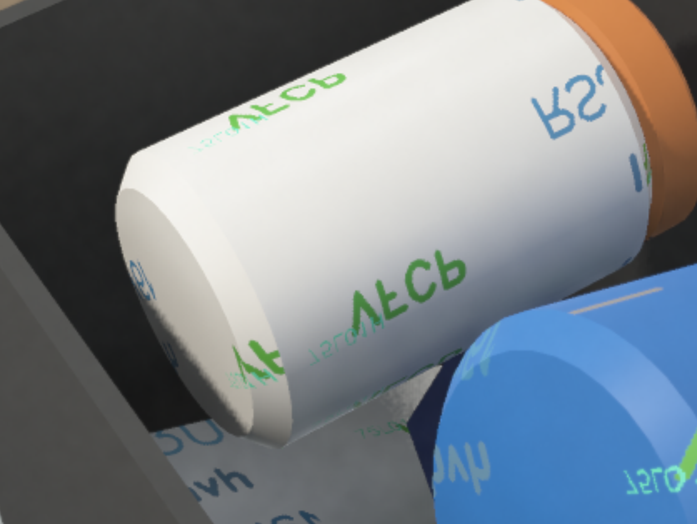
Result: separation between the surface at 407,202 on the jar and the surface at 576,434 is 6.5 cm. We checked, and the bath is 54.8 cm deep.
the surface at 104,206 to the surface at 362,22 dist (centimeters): 6.3
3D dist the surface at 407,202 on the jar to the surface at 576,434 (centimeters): 6.5
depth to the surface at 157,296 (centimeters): 32
